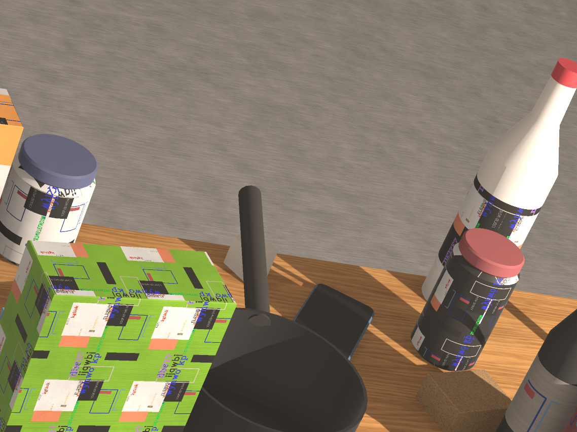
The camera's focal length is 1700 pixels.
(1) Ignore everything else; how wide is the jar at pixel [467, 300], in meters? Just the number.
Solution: 0.07
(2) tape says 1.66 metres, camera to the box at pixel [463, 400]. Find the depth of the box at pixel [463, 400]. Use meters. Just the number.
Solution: 1.66
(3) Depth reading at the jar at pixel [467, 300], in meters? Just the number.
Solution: 1.71
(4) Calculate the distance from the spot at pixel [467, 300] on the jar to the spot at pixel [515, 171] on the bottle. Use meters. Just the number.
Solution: 0.15
